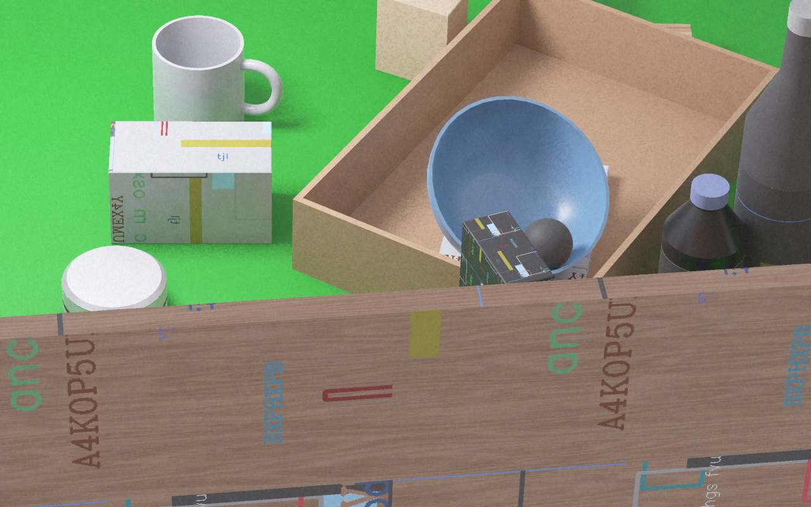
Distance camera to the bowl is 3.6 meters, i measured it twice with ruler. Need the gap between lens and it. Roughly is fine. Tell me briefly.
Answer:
The depth of the bowl is 3.6 meters.
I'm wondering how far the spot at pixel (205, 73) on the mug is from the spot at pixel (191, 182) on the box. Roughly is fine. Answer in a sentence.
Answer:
The direct distance between the spot at pixel (191, 182) on the box and the spot at pixel (205, 73) on the mug works out to 0.2 meters.
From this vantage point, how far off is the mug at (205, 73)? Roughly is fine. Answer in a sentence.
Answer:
The distance between the lens and the mug at (205, 73) is 3.7 meters.
